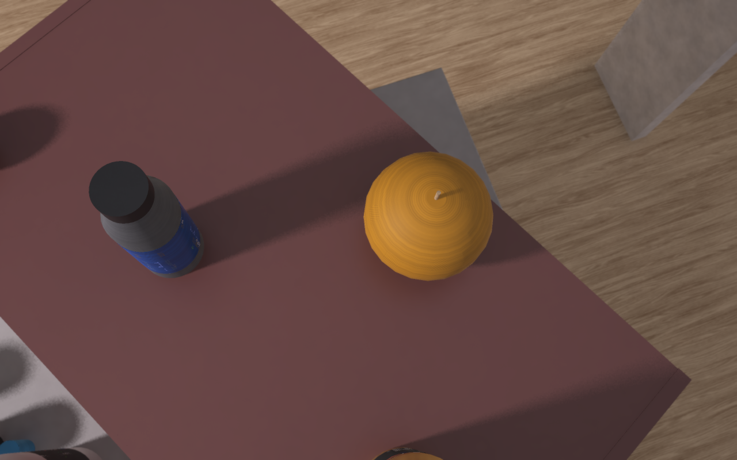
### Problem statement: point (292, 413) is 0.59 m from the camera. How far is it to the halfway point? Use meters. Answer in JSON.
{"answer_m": 0.295}

